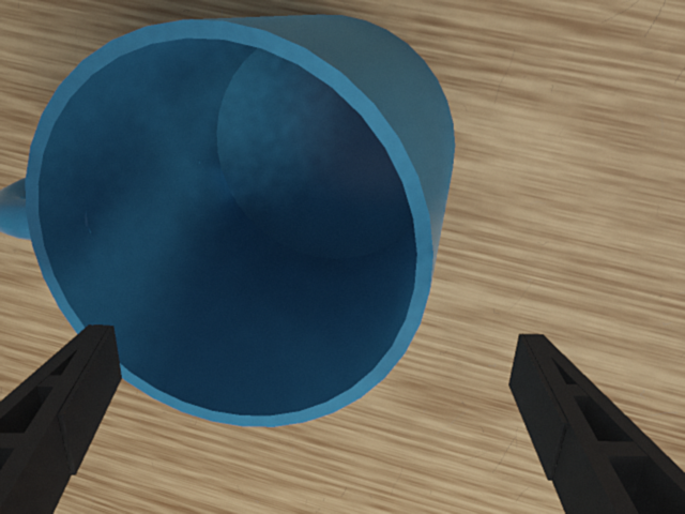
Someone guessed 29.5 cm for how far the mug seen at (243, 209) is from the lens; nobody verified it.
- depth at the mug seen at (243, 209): 22.2 cm
